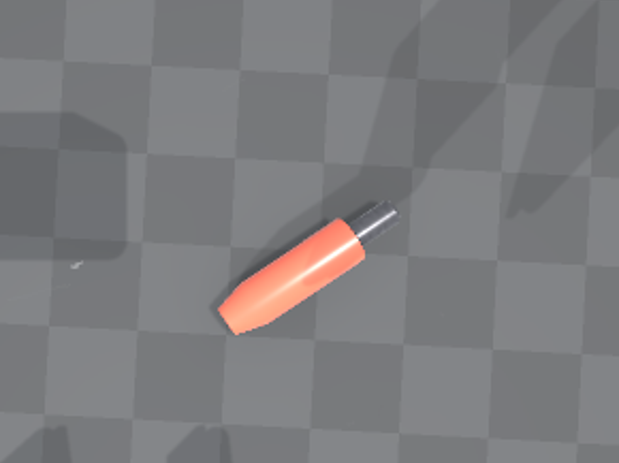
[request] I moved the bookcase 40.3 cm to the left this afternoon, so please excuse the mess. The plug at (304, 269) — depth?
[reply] It's roughly 13.6 cm from the lens.
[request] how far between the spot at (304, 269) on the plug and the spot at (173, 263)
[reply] Straight line: 2.9 cm.
